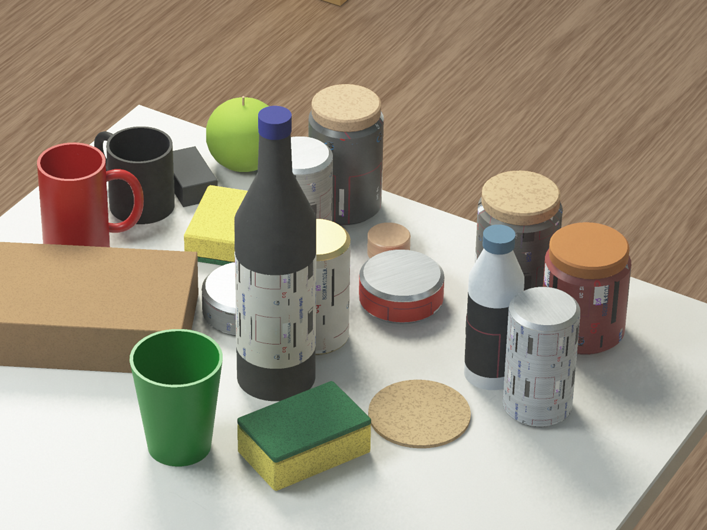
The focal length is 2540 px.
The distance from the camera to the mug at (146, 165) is 260 cm.
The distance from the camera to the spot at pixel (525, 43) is 419 cm.
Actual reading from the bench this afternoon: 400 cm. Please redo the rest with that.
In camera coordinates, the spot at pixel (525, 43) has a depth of 400 cm.
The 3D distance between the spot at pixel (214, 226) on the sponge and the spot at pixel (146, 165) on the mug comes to 9 cm.
